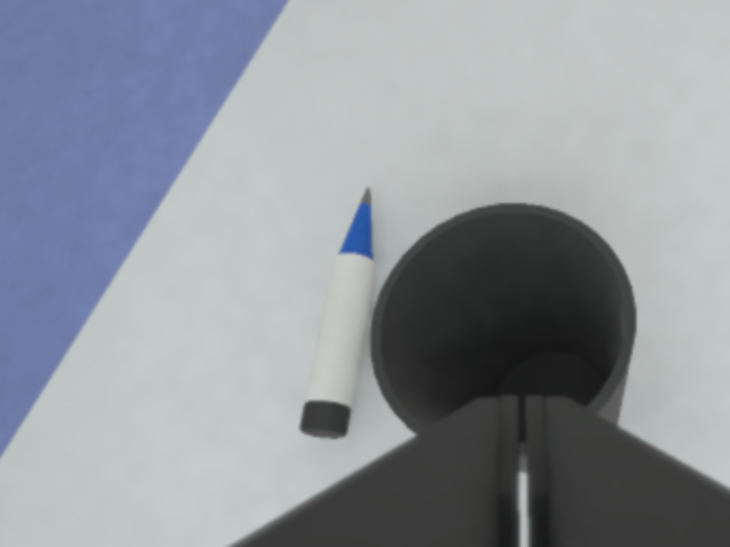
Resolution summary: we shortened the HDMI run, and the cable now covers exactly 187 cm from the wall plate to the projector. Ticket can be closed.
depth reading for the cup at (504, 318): 25 cm
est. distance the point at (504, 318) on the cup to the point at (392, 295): 6 cm
